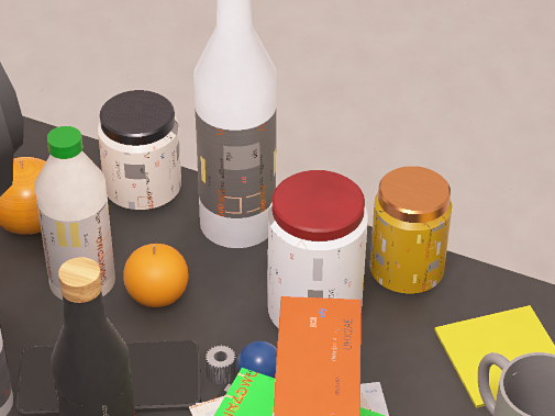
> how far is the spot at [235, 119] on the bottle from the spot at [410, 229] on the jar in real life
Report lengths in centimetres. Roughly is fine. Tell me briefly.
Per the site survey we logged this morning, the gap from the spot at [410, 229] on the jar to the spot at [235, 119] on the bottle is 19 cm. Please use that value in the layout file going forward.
It comes to 19 cm.
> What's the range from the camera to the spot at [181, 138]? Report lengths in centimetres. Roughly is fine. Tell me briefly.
It's 264 cm away.
